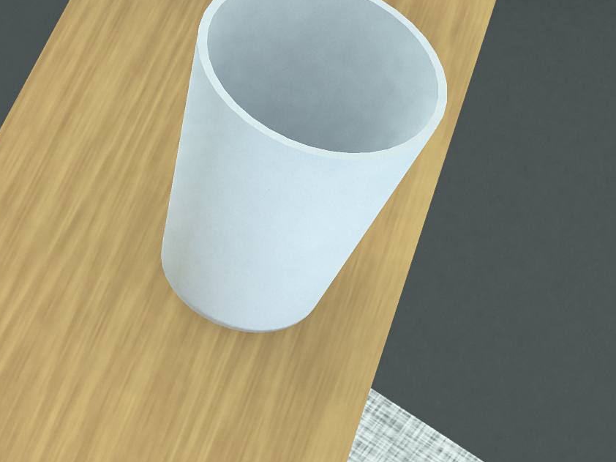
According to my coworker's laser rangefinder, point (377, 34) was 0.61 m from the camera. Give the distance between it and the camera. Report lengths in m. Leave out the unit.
0.61
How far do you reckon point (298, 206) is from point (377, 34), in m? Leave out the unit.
0.058
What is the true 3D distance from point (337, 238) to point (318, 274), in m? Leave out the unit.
0.018
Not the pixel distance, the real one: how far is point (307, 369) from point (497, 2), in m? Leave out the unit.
1.8
